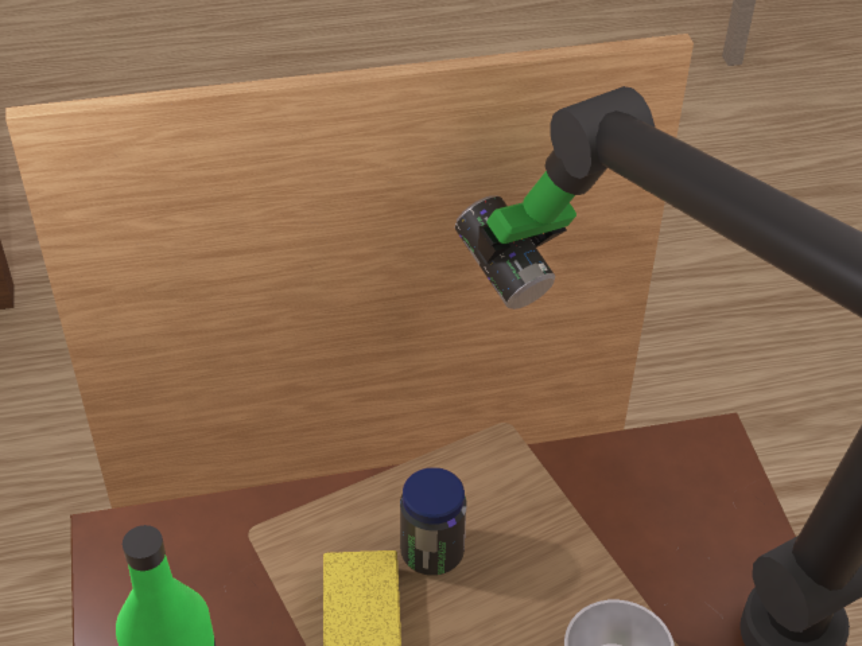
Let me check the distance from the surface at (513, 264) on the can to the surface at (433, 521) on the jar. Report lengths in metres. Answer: 0.36 m
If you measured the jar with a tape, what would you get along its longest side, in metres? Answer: 0.11 m
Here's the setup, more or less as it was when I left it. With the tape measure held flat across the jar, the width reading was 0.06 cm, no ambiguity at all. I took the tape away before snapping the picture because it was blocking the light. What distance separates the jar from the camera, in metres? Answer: 1.27 m
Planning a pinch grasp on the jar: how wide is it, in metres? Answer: It looks closer to 0.06 m, so I'd double-check that 0.06 cm.
